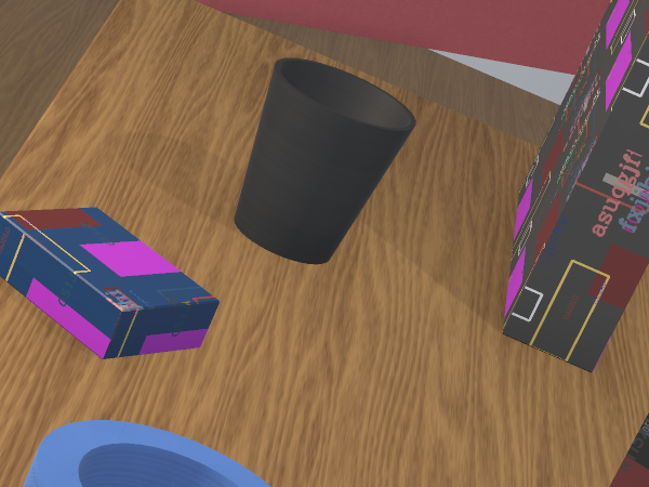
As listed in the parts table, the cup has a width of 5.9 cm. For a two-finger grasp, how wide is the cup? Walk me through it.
Real span = 5.9 cm, as given
So the width is 5.9 cm.
